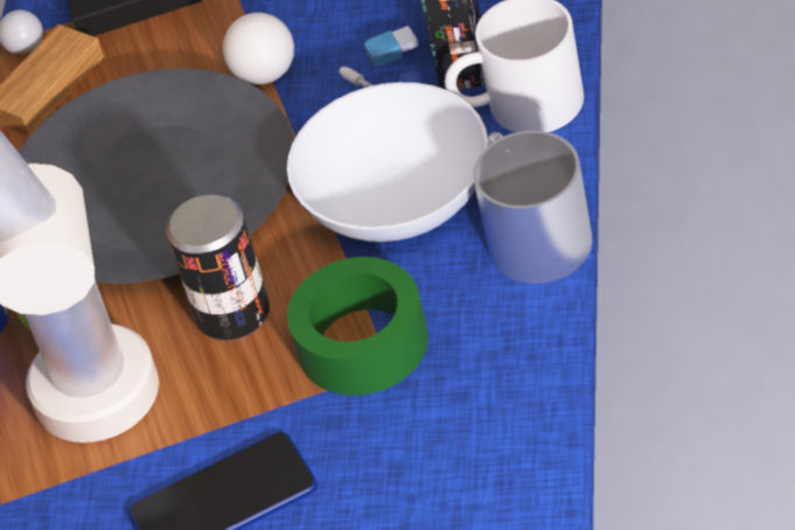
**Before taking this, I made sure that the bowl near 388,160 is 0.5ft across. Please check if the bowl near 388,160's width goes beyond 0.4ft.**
yes

